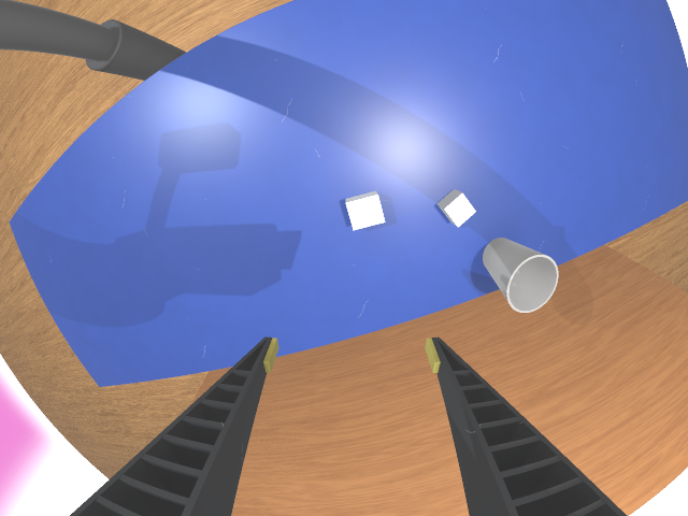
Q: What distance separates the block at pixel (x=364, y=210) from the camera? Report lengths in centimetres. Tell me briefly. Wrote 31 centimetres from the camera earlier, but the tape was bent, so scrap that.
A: Depth: 35.9 cm.
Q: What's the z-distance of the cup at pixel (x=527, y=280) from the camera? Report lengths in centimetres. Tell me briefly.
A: Around 36.8 cm.
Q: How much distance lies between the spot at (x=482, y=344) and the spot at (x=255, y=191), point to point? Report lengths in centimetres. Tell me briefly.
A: About 70.3 cm, straight-line.
